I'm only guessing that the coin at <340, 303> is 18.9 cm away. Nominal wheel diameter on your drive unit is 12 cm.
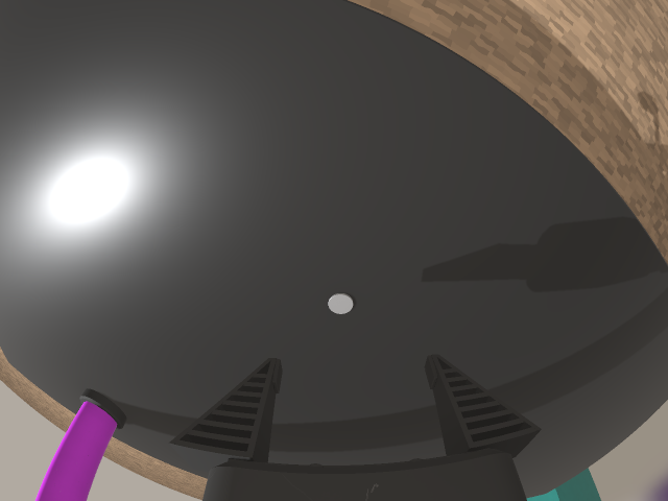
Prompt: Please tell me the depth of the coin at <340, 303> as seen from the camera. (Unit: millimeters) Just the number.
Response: 220

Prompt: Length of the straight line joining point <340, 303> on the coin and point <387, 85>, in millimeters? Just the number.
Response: 153

